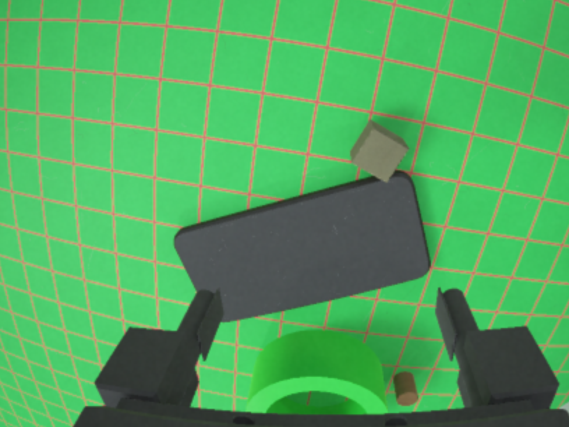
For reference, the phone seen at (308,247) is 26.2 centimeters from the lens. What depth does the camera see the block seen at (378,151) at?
21.7 centimeters.
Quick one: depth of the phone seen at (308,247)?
26.2 centimeters.
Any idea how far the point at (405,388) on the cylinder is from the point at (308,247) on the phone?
14 centimeters.
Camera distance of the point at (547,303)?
27.4 centimeters.
